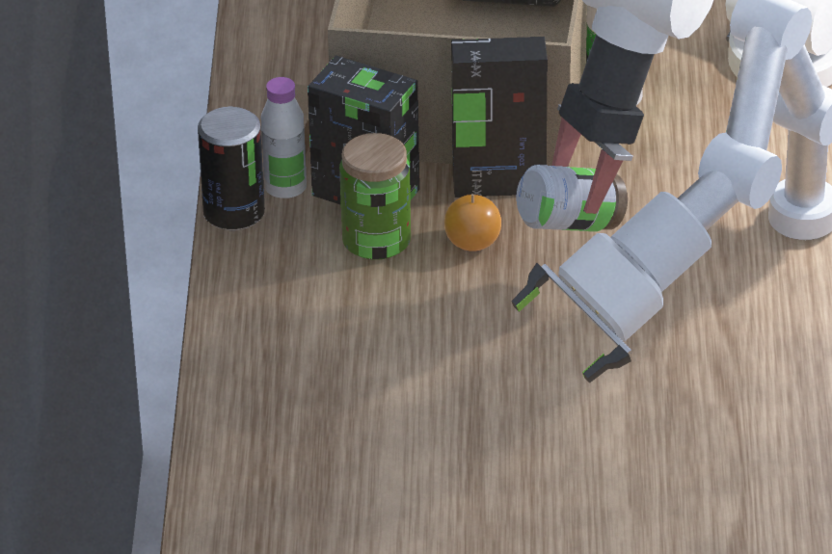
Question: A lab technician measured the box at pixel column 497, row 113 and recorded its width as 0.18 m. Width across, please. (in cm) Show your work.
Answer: Physical size ≈ 18.0 cm, as given
There's nothing to calculate: the width is 18.0 cm.
